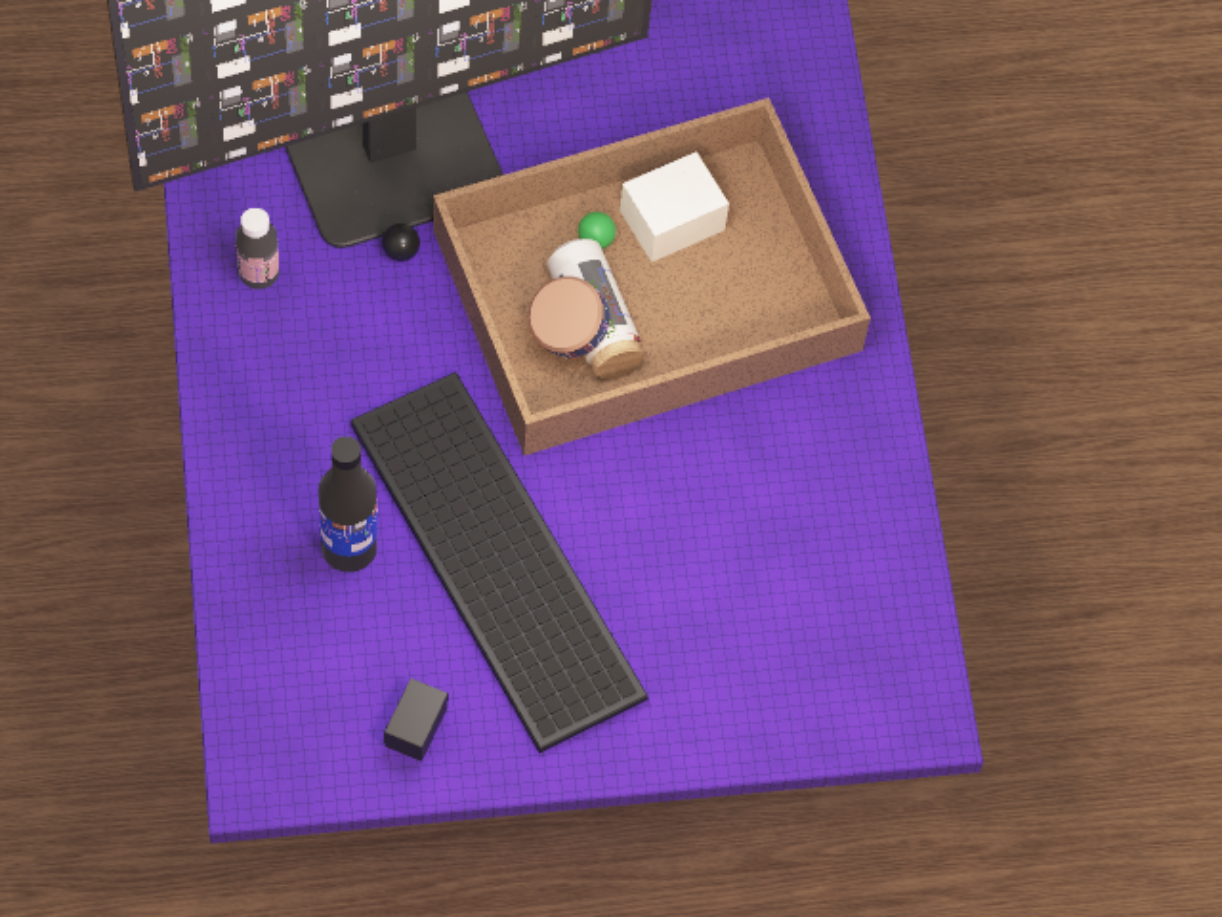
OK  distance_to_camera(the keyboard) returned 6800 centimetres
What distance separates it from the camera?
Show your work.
6800 centimetres can't be right, so I'll go by the picture.
Actual span ≈ 12.6 cm
Opposite edges: (447, 589), (548, 531)
Span in pixels = √((548 − 447)² + (589 − 531)²) = 116 px
Focal length ≈ 3400 px
Distance = focal length × actual span ÷ span in pixels = 3400 × 12.6 ÷ 116 = 369.3 cm
